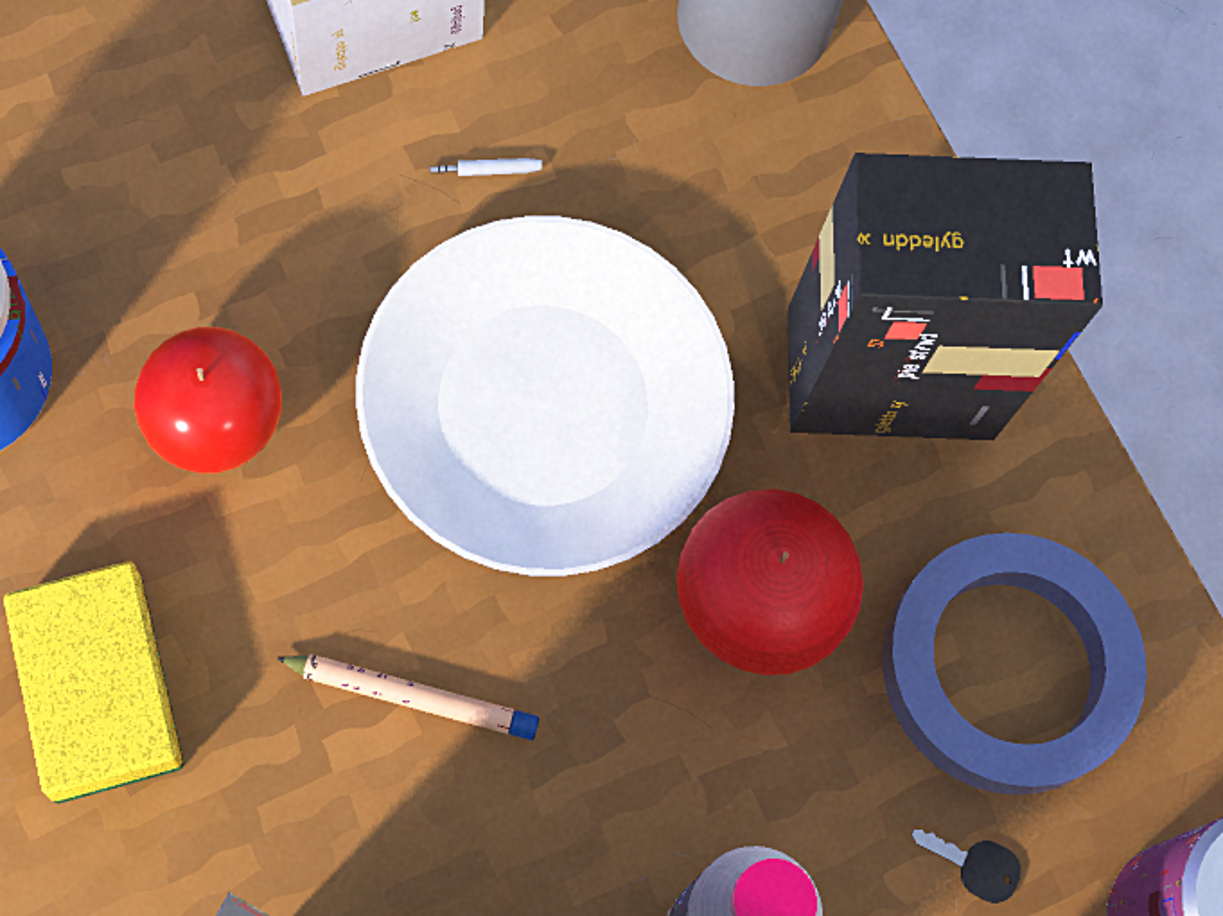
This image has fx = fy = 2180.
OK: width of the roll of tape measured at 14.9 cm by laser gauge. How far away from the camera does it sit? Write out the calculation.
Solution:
Actual span ≈ 14.9 cm (given)
Opposite edges: (920, 571), (1107, 758)
Apparent span = √((1107 − 920)² + (758 − 571)²) = 264 px
Depth = focal length × actual span ÷ apparent span = 2180 × 14.9 ÷ 264 = 123.0 cm
